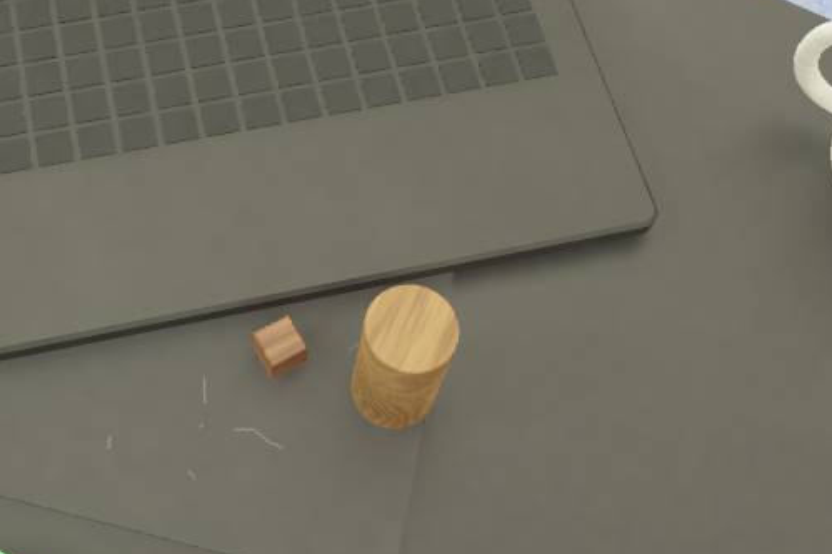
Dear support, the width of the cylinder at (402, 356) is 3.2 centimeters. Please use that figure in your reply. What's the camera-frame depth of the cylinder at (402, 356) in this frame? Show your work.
True size ≈ 3.2 cm, as given
Edge pixels: (361, 343), (445, 371)
Apparent size = sqrt((445 - 361)^2 + (371 - 343)^2) = 89 px
Focal length ≈ 1210 px
Distance = focal length * true size / apparent size = 1210 * 3.2 / 89 = 43.5 cm
